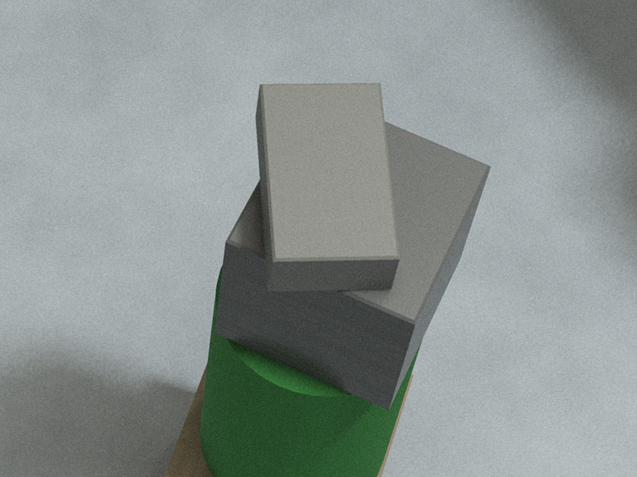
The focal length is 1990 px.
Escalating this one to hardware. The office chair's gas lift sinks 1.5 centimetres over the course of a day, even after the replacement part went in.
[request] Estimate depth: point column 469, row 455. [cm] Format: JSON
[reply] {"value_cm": 55}
